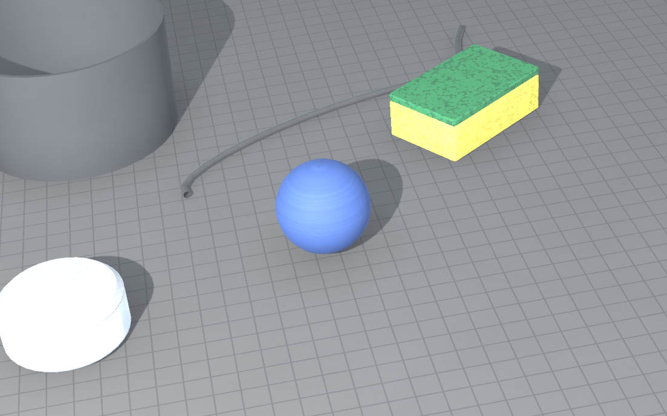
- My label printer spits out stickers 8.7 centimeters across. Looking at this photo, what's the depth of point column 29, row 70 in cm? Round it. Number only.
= 112
